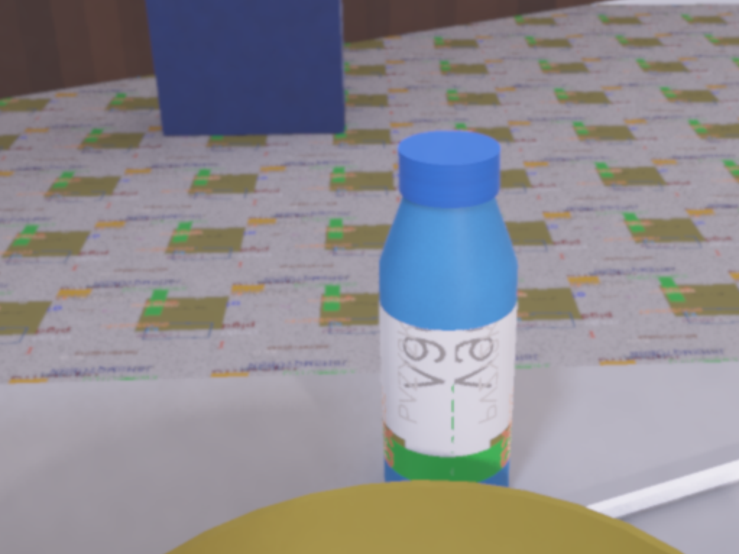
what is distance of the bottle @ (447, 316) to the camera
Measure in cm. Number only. 31.1
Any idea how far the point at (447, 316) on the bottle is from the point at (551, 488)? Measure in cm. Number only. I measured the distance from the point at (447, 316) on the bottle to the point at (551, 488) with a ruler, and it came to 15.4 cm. 15.4
